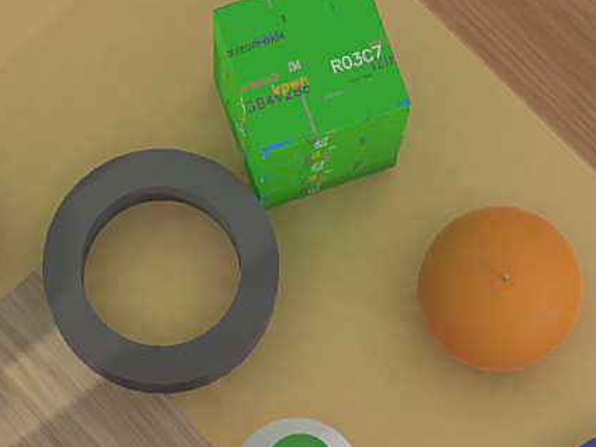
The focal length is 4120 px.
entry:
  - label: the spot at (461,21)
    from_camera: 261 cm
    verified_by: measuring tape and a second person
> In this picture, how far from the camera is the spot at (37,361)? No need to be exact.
193 cm.
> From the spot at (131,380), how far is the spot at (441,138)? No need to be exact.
19 cm.
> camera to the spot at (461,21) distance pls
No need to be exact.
261 cm.
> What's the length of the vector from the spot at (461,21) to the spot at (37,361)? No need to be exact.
74 cm.
